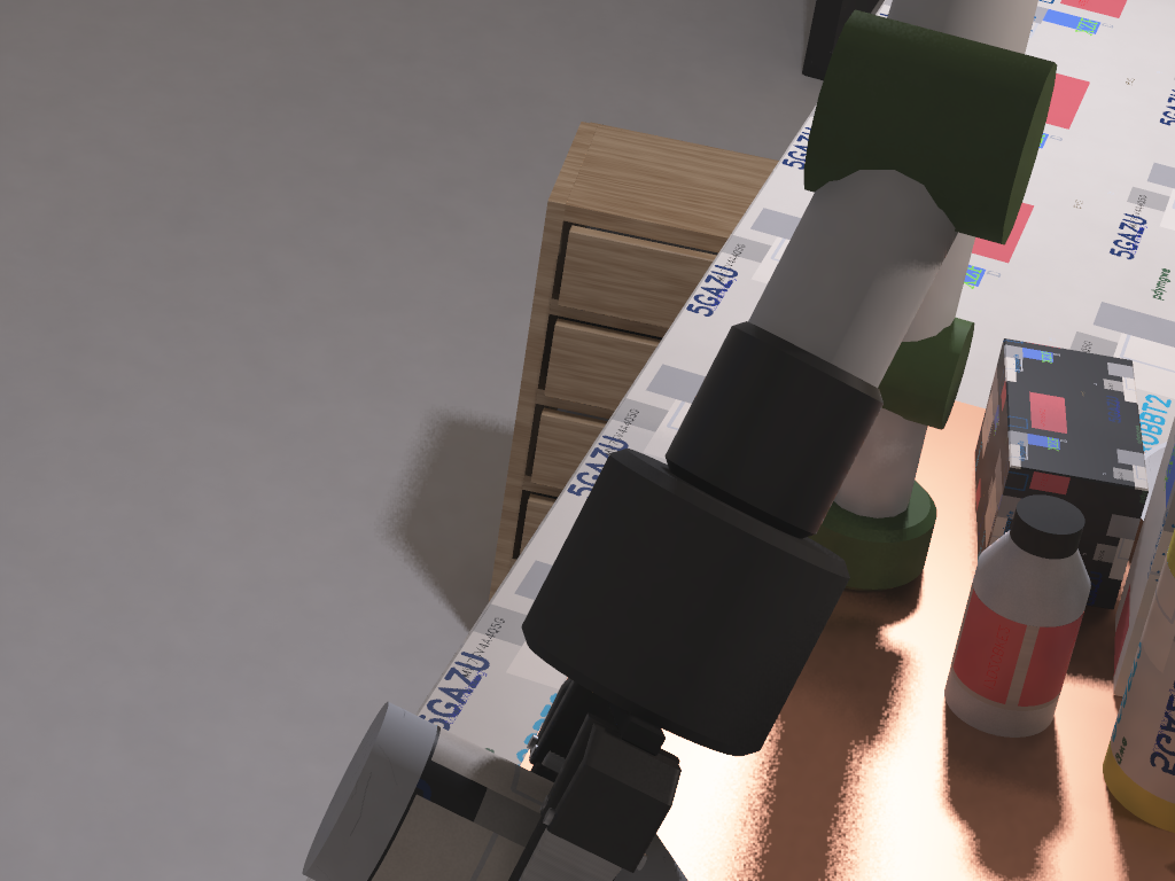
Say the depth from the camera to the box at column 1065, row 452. 132 cm
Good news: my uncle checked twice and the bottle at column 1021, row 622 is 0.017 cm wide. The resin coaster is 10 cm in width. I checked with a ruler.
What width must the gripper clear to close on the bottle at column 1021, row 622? 0.017 cm can't be right. It looks like about 5 cm.
